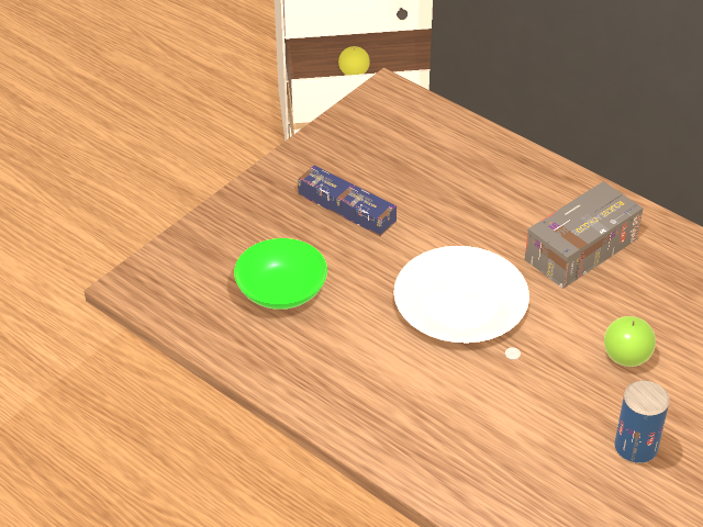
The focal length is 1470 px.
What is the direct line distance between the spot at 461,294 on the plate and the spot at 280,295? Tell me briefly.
~0.3 meters
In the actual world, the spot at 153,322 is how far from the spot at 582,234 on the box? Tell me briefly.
0.73 meters or so.
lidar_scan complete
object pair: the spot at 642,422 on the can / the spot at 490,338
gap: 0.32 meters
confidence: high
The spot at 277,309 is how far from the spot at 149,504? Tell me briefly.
0.95 meters
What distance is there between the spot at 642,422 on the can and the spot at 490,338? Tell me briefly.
I get 0.32 meters.
